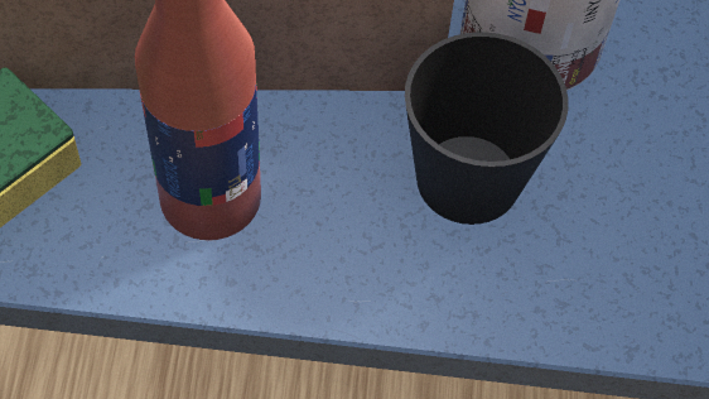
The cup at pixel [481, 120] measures 3.3 inches across.
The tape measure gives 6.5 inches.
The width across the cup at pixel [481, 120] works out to 6.5 inches.
